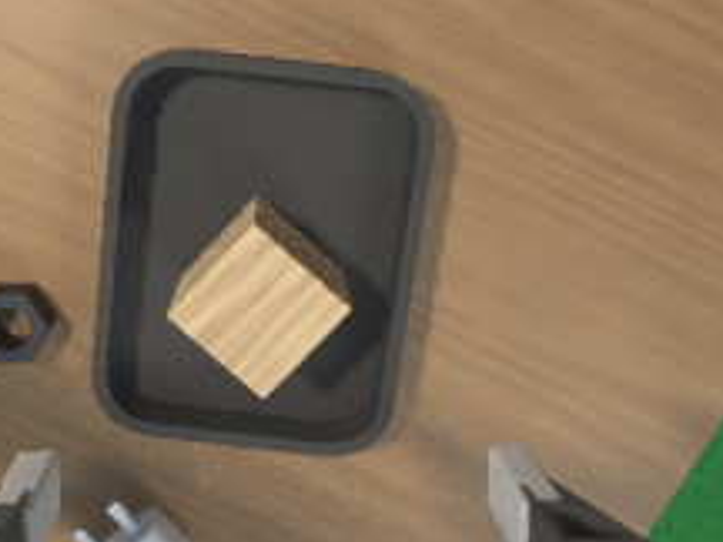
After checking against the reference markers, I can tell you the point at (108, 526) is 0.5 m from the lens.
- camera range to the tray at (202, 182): 0.44 m
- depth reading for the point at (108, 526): 0.5 m
